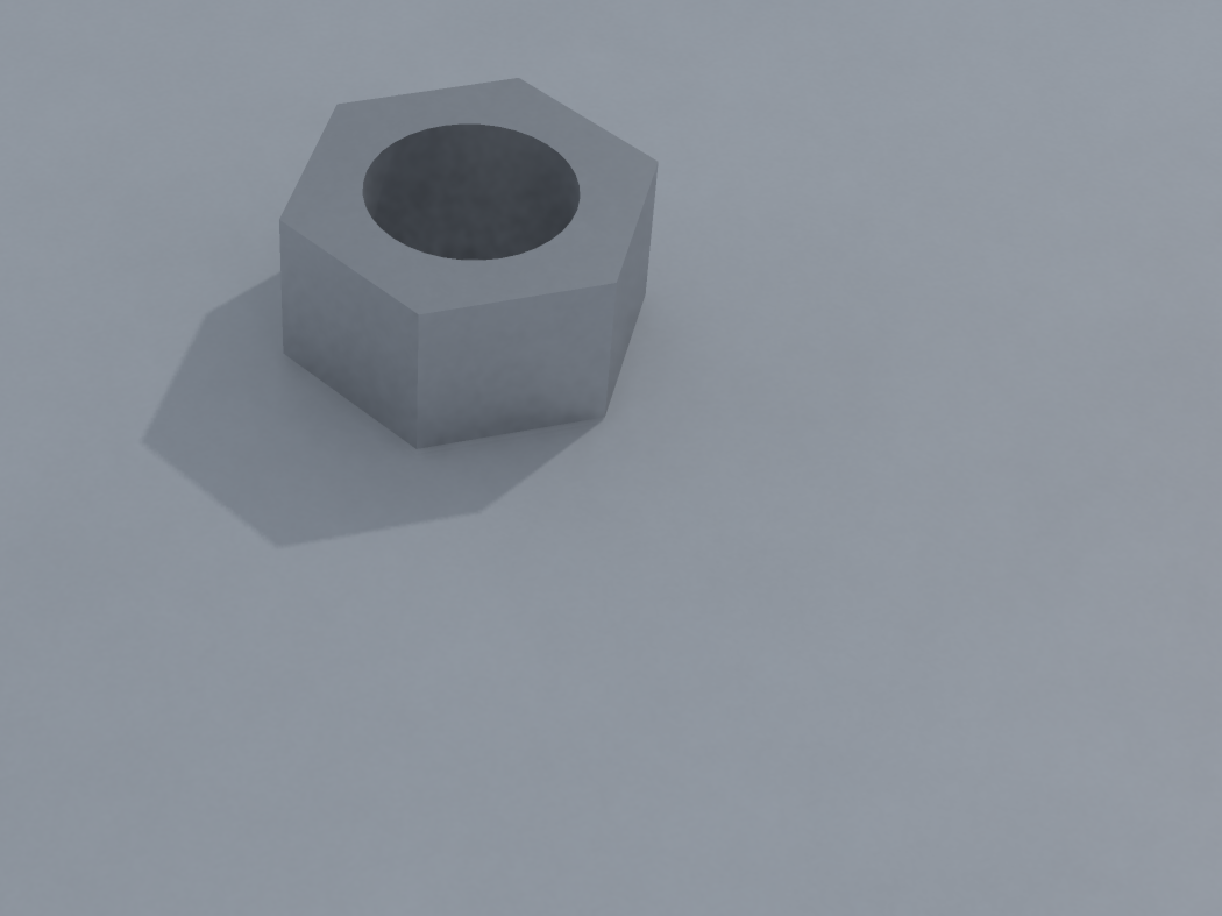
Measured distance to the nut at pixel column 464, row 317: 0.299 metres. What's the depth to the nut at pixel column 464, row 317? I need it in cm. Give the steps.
Distance = 29.9 cm (as stated)
Answer: 29.9 cm
